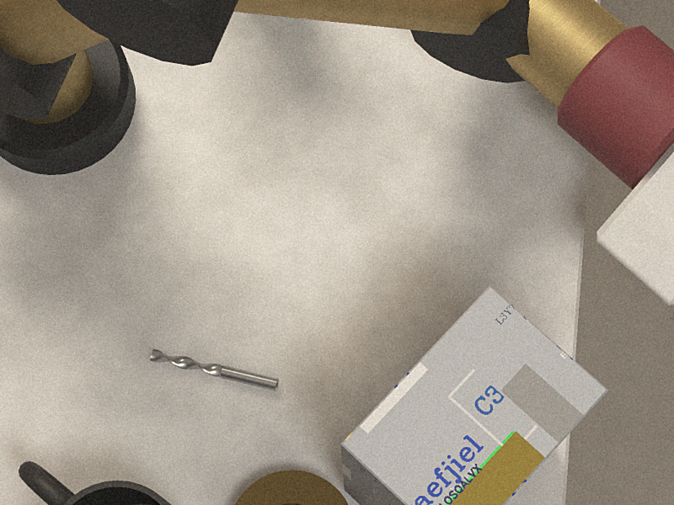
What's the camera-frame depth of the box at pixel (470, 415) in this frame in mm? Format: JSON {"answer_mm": 617}
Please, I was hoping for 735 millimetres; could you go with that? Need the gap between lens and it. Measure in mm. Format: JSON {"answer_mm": 617}
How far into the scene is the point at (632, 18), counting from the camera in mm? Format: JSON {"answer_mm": 1685}
